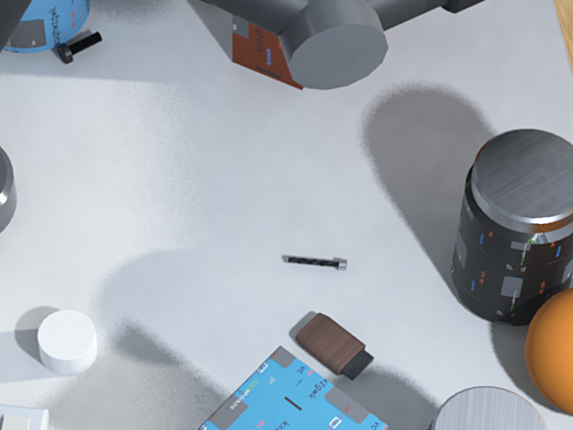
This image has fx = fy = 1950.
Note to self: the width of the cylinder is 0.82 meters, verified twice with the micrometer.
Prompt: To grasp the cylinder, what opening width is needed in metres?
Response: About 0.04 meters, going by the photo. Is 0.82 meters a typo?

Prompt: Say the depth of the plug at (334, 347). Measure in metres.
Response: ~1.24 meters

